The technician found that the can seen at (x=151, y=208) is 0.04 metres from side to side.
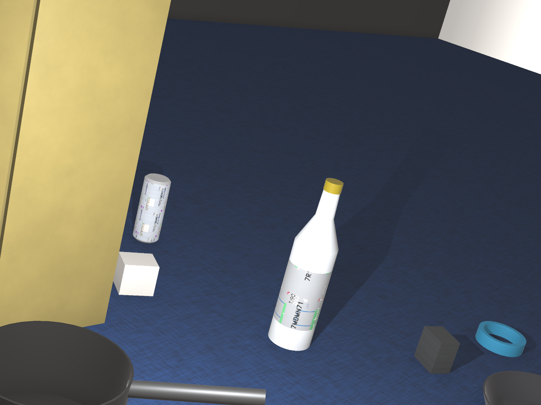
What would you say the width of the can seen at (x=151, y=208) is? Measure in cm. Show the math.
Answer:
Real span = 4.0 cm (given)
So the width is 4.0 cm.
